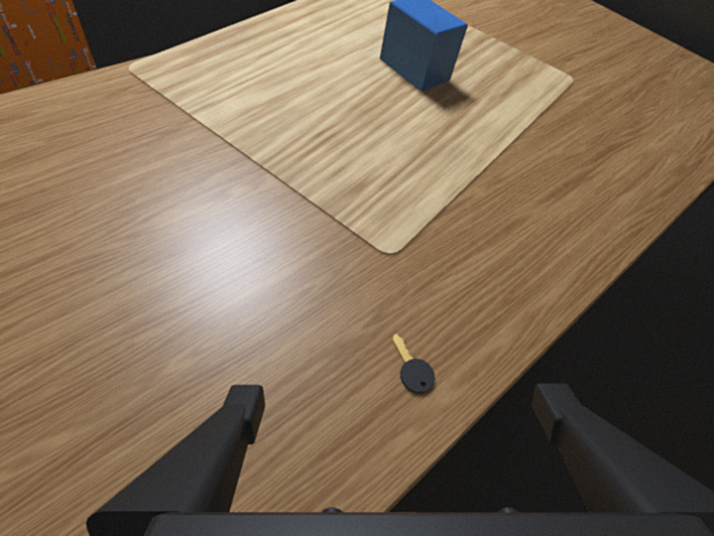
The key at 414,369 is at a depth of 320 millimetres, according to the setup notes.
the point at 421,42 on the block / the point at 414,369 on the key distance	374 millimetres
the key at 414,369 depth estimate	320 millimetres
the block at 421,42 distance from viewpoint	498 millimetres
